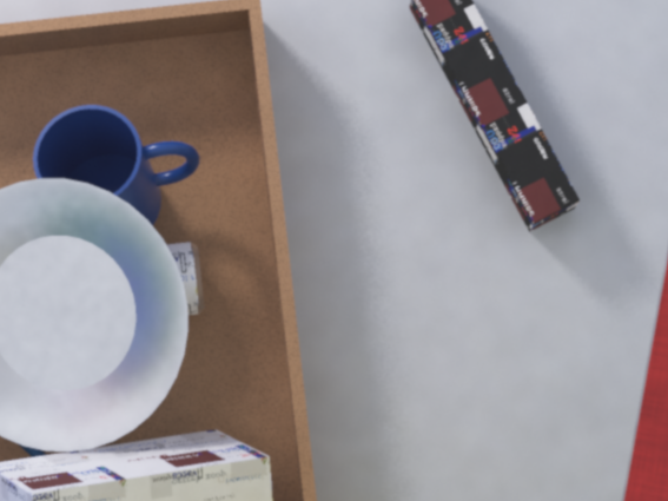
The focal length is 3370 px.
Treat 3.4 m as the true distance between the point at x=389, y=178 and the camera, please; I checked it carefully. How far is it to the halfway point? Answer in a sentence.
That would be 1.7 m.
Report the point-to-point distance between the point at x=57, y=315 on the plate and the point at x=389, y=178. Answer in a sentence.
Going straight from the point at x=57, y=315 on the plate to the point at x=389, y=178 covers 0.37 m.
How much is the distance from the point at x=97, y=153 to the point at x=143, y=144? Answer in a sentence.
The 3D distance between the point at x=97, y=153 and the point at x=143, y=144 comes to 0.05 m.
